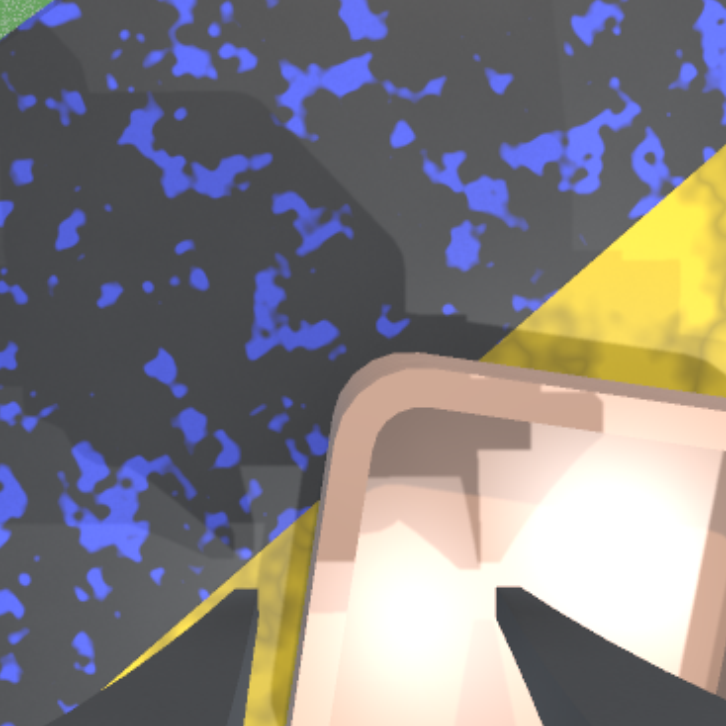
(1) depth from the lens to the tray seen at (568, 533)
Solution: 6.6 in.
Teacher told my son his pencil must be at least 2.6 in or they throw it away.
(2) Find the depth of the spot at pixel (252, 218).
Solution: 6.3 in.
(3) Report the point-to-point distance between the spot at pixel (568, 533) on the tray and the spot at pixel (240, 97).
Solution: 4.1 in.
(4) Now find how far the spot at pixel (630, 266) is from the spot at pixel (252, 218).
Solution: 2.9 in.
